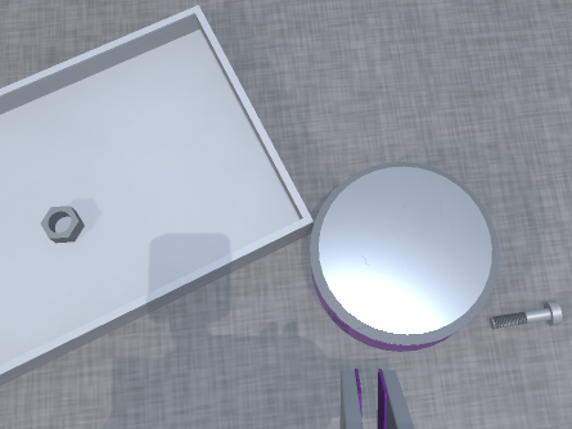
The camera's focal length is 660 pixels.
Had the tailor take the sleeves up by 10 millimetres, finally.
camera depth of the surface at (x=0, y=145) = 354 millimetres.
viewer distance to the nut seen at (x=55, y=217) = 336 millimetres.
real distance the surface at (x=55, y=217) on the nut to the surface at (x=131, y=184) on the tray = 39 millimetres.
